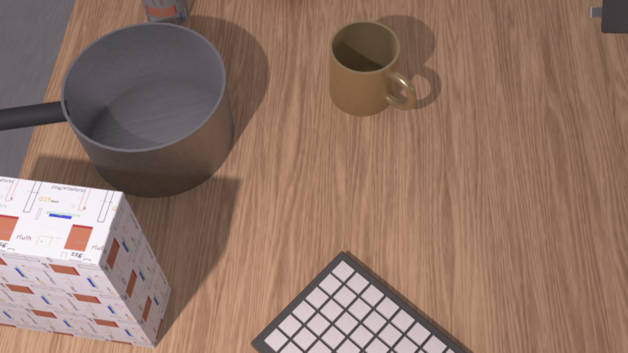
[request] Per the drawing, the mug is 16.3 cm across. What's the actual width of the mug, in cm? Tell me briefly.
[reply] 16.3 centimetres wide.
